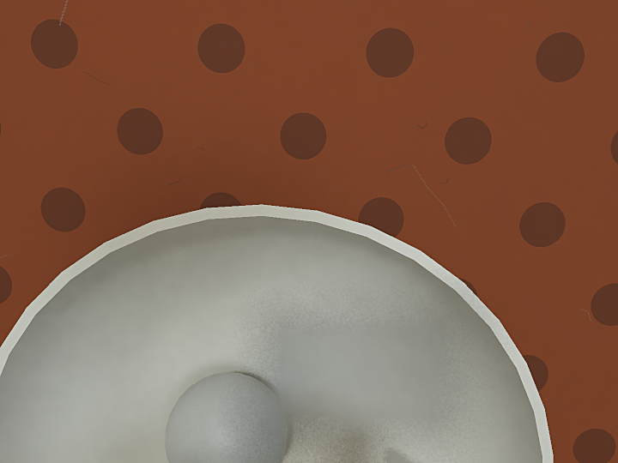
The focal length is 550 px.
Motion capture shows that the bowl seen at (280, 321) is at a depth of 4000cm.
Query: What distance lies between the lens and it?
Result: I think there's been a mix-up: it looks like 19.4cm, not 4000cm.
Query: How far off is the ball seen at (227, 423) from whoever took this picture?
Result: That's 16.3cm.
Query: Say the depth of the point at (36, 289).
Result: 19.8cm or so.
